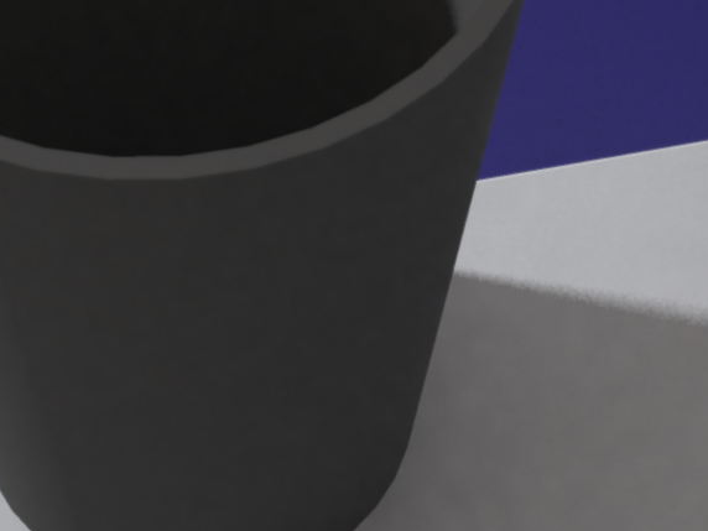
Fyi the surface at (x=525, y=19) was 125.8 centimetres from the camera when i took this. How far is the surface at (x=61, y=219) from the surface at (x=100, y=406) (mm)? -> approx. 39 mm
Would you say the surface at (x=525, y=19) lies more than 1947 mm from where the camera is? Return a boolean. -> false
